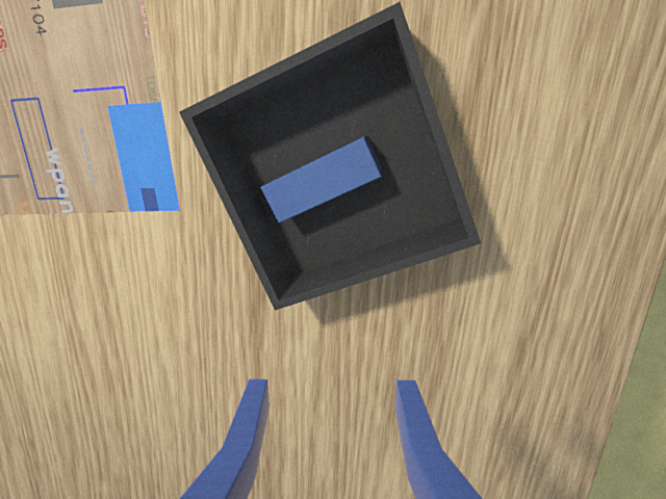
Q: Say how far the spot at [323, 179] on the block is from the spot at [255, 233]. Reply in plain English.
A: Measured point to point, the spot at [323, 179] on the block and the spot at [255, 233] are 7 centimetres apart.
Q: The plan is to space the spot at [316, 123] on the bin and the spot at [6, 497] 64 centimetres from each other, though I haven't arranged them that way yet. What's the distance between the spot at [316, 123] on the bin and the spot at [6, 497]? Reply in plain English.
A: Between the spot at [316, 123] on the bin and the spot at [6, 497], the distance is 63 centimetres.
